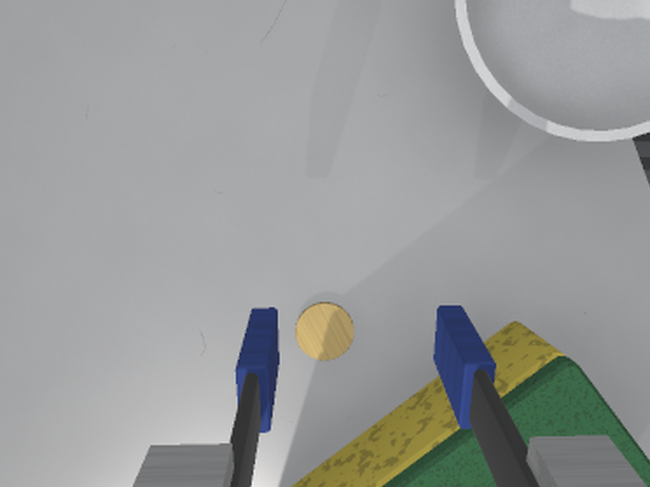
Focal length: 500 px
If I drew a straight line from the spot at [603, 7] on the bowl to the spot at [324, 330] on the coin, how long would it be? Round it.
0.13 m.
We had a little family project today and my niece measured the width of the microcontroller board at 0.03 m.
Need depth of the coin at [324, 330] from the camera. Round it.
0.16 m.
